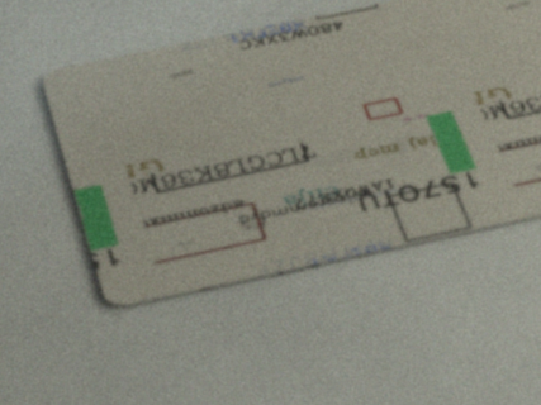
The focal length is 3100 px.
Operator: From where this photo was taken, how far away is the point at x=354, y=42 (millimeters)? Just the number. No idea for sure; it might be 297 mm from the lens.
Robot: 472
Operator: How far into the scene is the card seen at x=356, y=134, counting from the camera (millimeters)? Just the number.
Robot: 455
